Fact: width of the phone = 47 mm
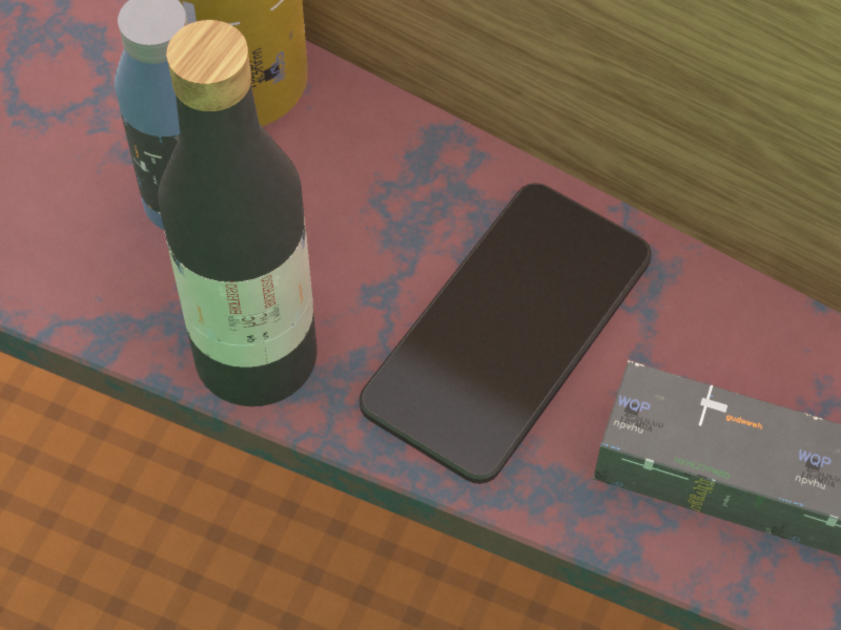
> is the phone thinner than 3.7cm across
no
